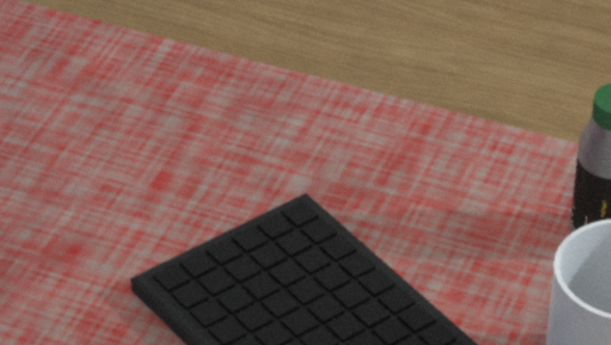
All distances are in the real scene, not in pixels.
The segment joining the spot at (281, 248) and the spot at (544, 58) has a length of 148 cm.
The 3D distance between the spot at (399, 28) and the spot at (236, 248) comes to 151 cm.
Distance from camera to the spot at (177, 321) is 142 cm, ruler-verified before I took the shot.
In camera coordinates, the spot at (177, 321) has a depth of 142 cm.
